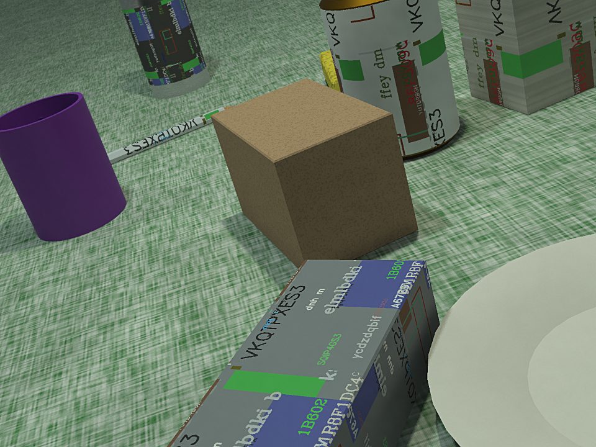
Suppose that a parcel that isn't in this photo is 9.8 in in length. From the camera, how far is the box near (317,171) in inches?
Its depth is about 15 in.
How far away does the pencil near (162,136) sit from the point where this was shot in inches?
That's 26.5 in.
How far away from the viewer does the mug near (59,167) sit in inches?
Around 20.3 in.
